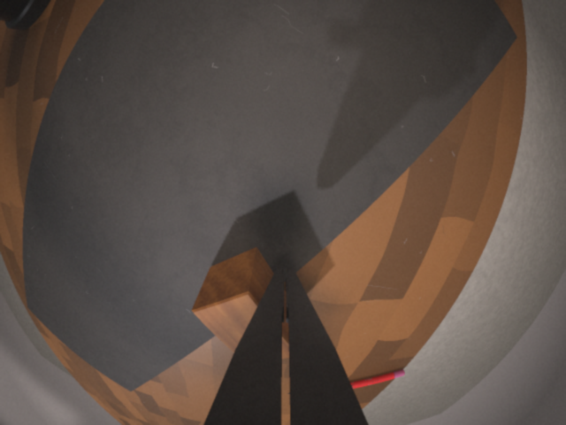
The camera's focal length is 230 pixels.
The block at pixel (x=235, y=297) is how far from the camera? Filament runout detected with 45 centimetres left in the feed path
10.8 centimetres
